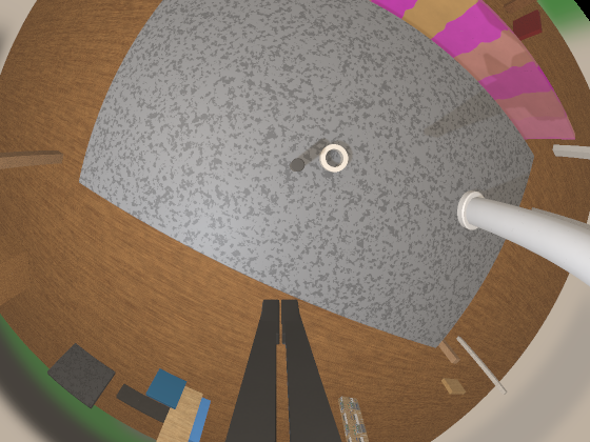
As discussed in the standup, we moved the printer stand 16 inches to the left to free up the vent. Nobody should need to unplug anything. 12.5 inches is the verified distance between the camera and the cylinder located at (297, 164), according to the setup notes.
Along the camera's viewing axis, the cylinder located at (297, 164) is 12.5 inches out.
